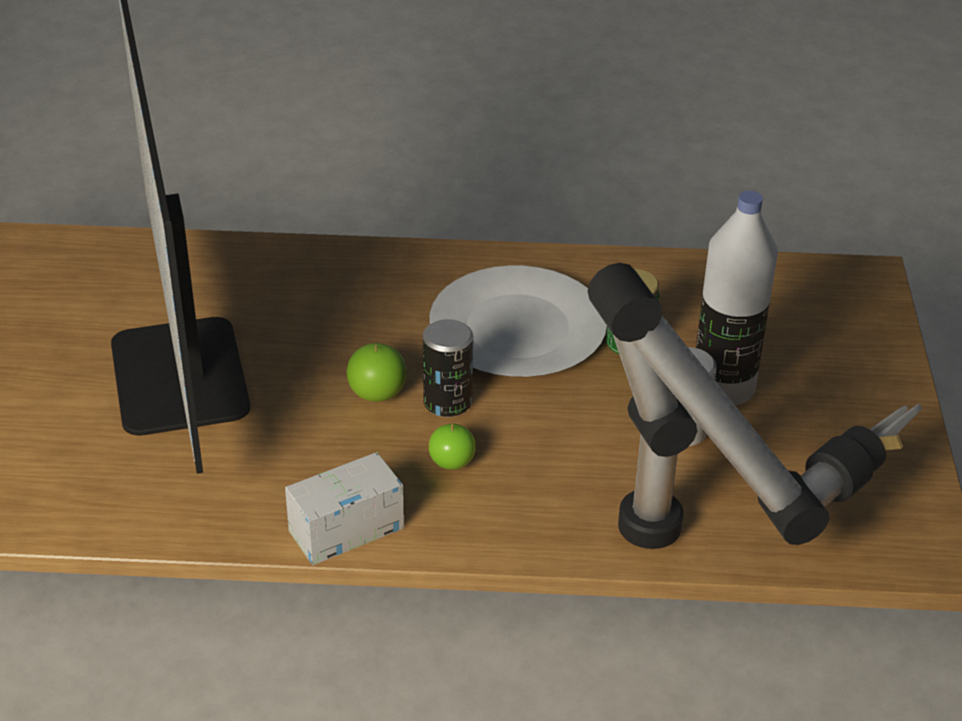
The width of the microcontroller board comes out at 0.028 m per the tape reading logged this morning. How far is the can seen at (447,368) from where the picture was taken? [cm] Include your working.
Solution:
True size ≈ 6.4 cm
Opposite edges: (423, 368), (472, 368)
Apparent size = 472 - 423 = 49 px
Focal length ≈ 1650 px
Distance from the camera = focal length · true size / apparent size = 1650 · 6.4 / 49 = 215.5 cm
